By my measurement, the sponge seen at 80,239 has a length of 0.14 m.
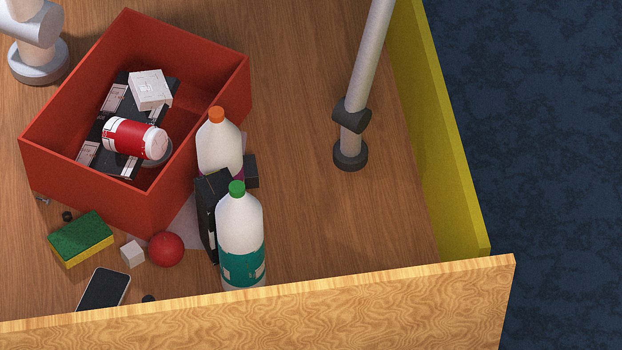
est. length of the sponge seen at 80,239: 0.14 m.
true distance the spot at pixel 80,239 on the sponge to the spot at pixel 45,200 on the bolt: 0.17 m.
